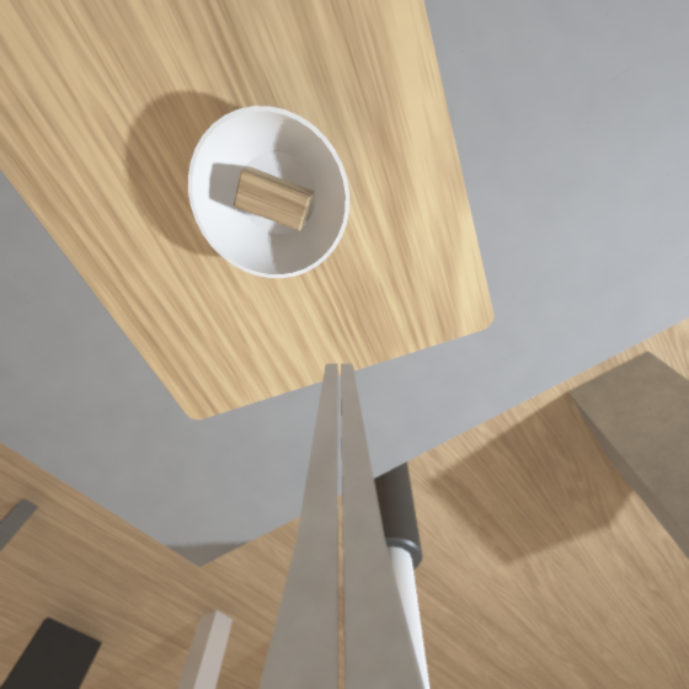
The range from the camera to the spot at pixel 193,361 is 15.5 in.
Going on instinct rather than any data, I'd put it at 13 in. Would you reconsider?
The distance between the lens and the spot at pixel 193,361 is 15.5 in.
